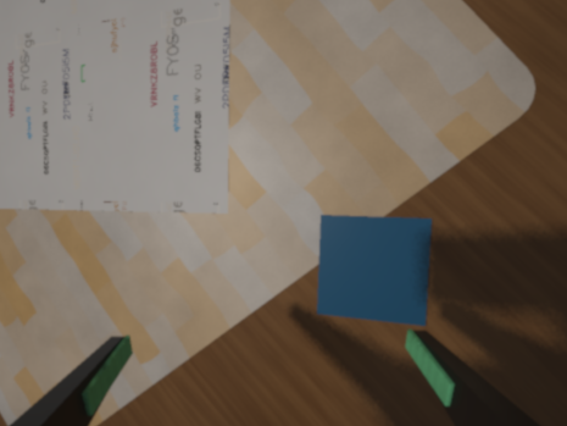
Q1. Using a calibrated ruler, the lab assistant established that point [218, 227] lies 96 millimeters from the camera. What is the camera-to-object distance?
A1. 96 millimeters

